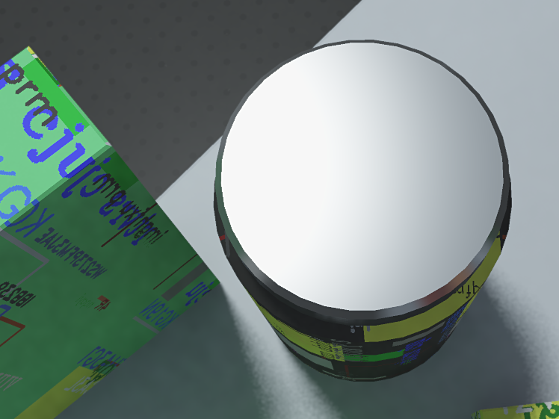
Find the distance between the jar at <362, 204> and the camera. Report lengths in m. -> Around 0.235 meters.
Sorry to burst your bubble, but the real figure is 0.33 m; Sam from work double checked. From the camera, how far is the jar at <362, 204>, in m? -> 0.33 meters.
